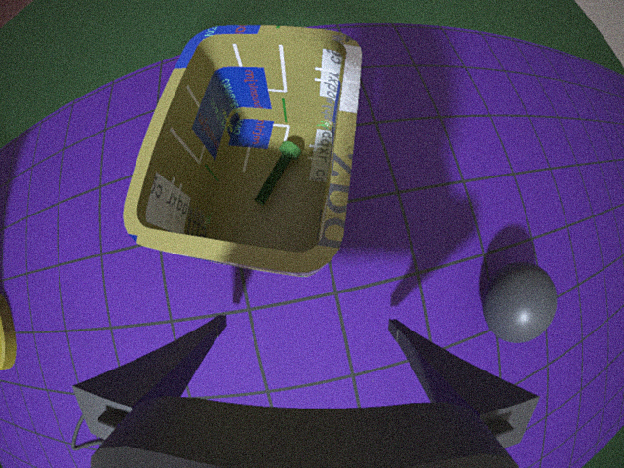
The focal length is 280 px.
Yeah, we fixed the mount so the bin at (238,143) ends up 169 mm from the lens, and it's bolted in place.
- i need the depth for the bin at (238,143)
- 169 mm
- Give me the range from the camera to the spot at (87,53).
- 1119 mm
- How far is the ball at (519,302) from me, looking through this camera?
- 116 mm
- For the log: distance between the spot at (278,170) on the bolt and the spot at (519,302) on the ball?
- 151 mm
